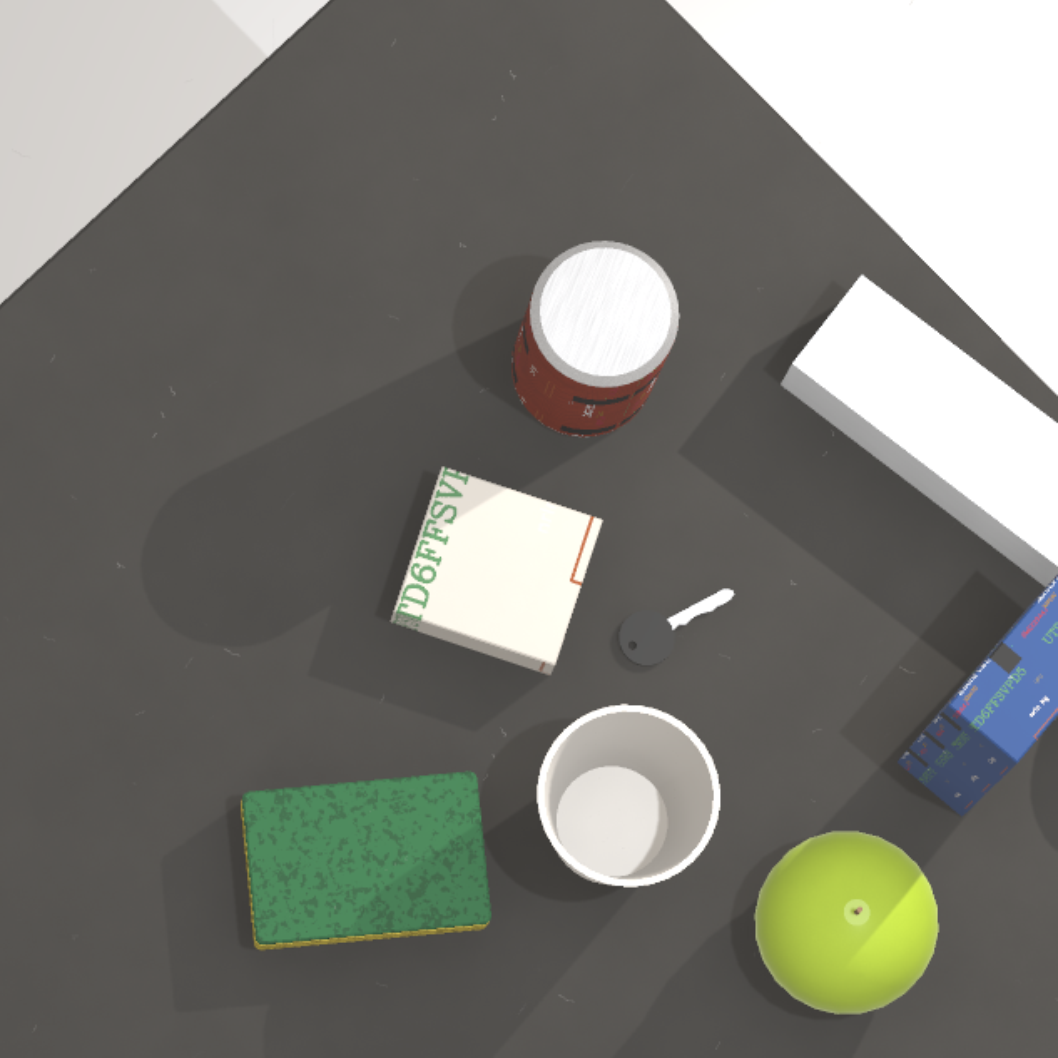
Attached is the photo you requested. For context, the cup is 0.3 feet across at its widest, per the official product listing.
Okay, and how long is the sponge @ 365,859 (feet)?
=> 0.4 feet
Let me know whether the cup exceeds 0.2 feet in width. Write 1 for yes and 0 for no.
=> 1
